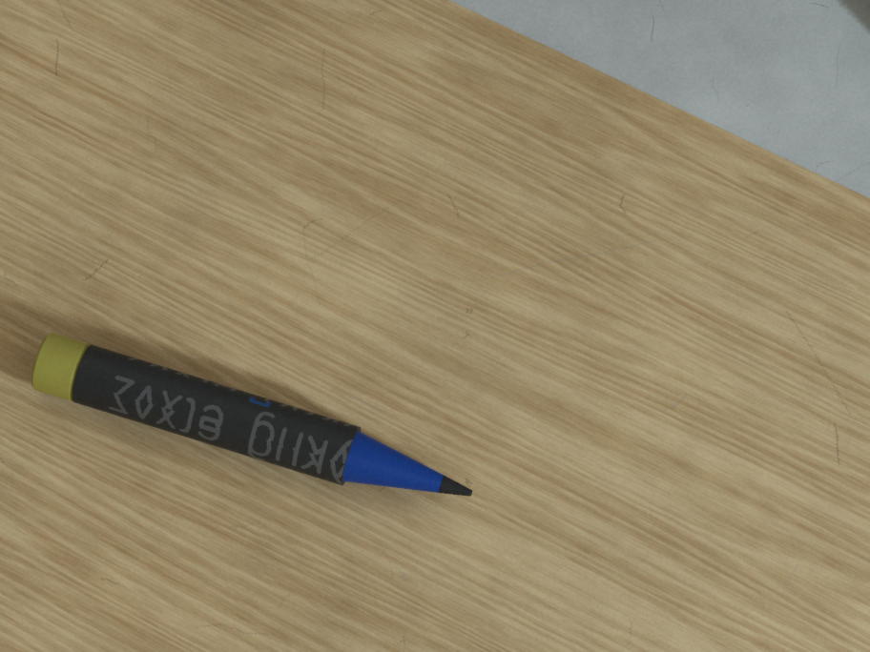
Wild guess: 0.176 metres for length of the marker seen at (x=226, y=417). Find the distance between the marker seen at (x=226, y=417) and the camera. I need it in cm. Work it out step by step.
Actual span ~ 13.1 cm
Opposite edges: (35, 358), (471, 493)
Apparent span = sqrt((471 - 35)**2 + (493 - 358)**2) = 456 px
Focal length ~ 3070 px
Depth = focal length * actual span / apparent span = 3070 * 13.1 / 456 = 88.2 cm
